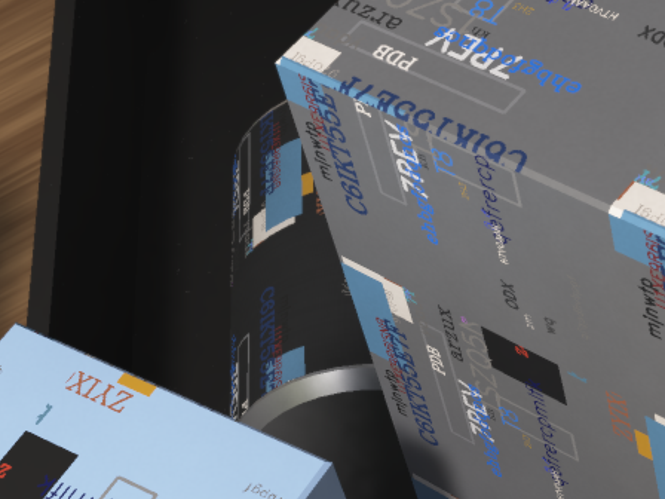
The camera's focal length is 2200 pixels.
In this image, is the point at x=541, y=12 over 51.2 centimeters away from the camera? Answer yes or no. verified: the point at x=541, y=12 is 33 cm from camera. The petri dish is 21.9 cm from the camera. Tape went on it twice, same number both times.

no

